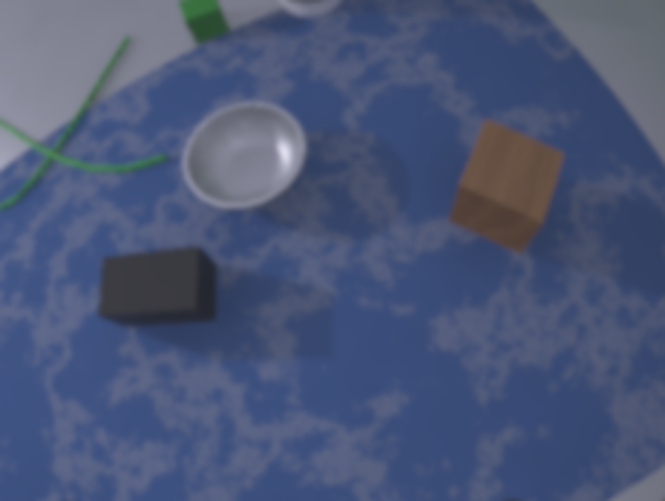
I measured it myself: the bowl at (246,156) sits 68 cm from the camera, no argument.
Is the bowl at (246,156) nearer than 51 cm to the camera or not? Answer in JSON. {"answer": false}
